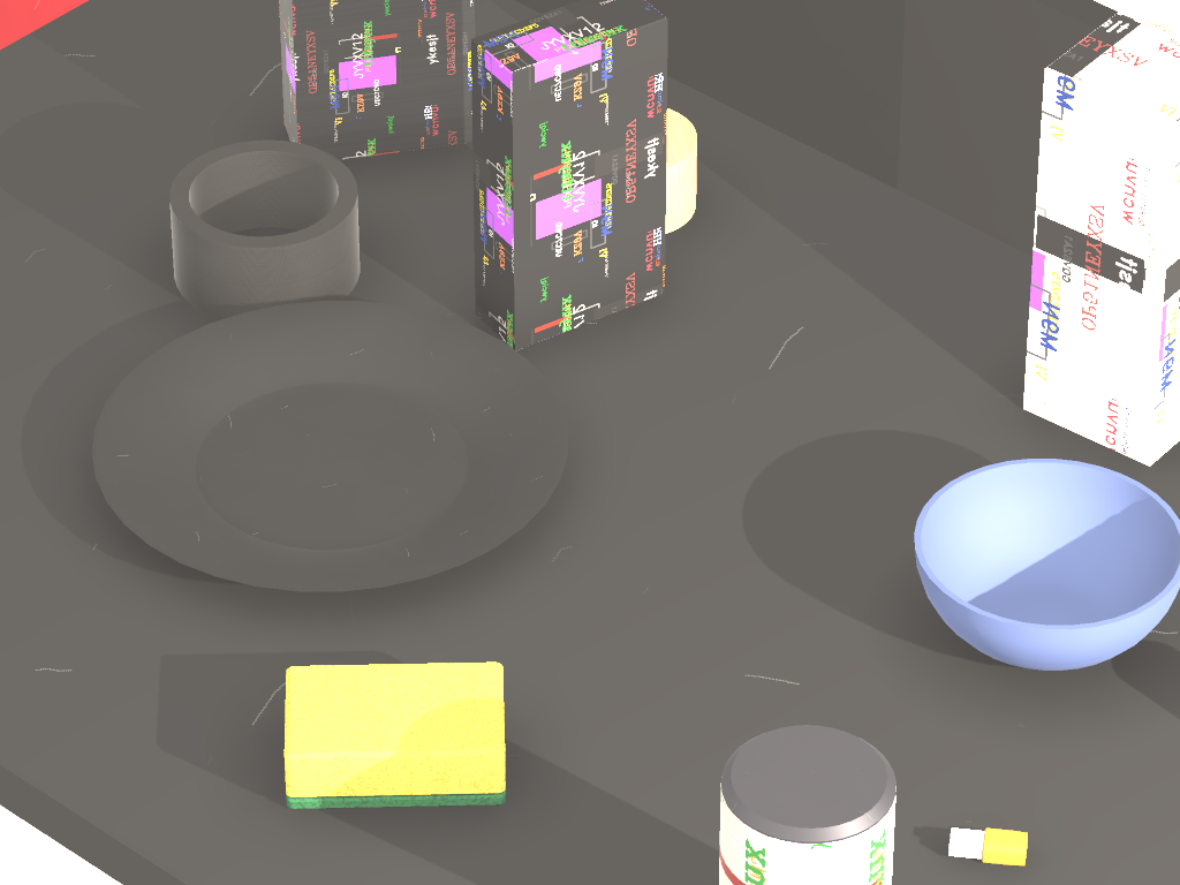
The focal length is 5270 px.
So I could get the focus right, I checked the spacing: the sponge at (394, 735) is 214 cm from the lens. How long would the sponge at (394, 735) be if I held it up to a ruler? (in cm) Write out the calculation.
Depth ≈ 214.0 cm, as given
Edges: (285, 737), (504, 733)
Apparent size = √((504 − 285)² + (737 − 733)²) = 219 px
Real size = depth × apparent size ÷ focal length = 214.0 × 219 ÷ 5270 = 8.9 cm
